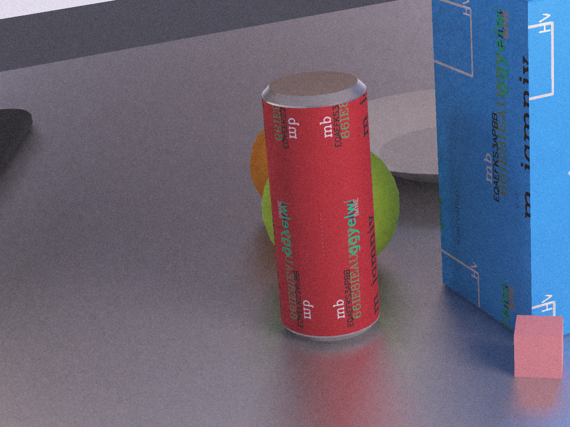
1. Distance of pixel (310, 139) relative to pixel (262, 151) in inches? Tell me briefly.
The Euclidean distance from pixel (262, 151) to pixel (310, 139) measures 7.6 inches.
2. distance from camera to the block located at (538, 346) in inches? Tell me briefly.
The camera sees the block located at (538, 346) at a depth of 25 inches.
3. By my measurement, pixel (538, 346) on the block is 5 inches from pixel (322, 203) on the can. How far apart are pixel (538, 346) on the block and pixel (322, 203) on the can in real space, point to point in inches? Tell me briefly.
From pixel (538, 346) on the block to pixel (322, 203) on the can it is 5 inches.
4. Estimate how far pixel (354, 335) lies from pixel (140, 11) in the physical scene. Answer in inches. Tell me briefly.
The direct distance between pixel (140, 11) and pixel (354, 335) works out to 178 inches.
